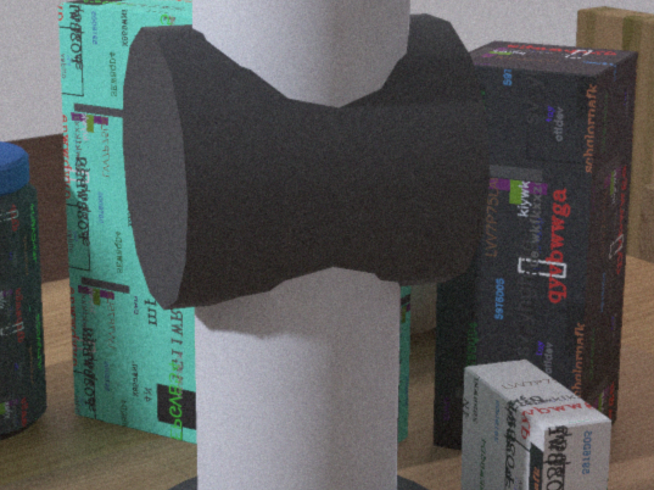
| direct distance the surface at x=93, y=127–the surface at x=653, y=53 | 329.1 centimeters |
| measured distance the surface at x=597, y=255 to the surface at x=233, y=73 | 27.2 centimeters |
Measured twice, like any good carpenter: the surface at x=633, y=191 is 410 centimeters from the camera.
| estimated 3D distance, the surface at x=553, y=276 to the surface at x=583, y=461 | 15.5 centimeters |
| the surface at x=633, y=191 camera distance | 410 centimeters |
